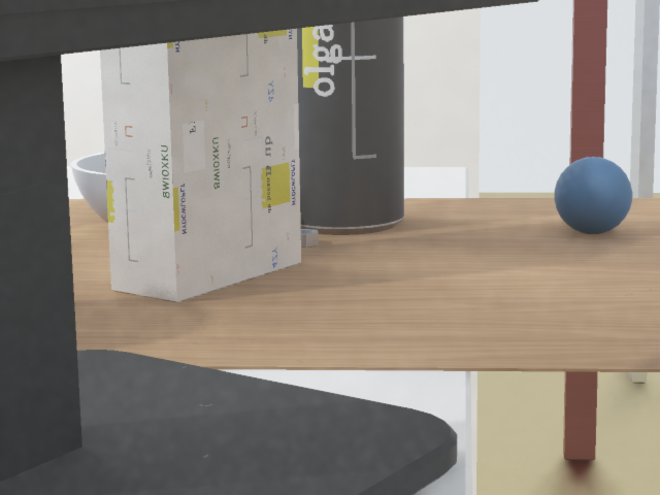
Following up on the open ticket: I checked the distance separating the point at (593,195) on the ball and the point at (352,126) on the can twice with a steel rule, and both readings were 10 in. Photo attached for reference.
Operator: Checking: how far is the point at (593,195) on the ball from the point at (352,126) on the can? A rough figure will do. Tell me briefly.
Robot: 10 in
